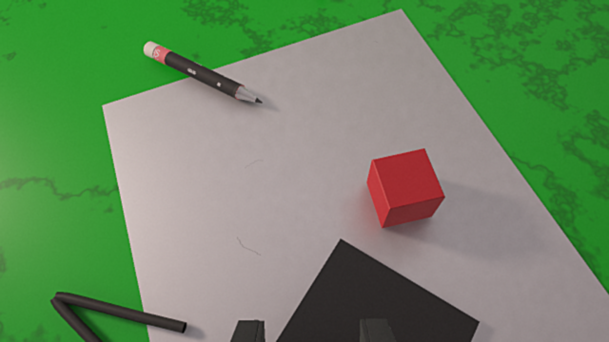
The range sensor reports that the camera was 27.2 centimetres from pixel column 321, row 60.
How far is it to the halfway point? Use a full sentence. That would be 13.6 centimetres.
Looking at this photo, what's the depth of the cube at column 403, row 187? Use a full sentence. Seen from the camera, the cube at column 403, row 187 lies at a depth of 19.7 centimetres.
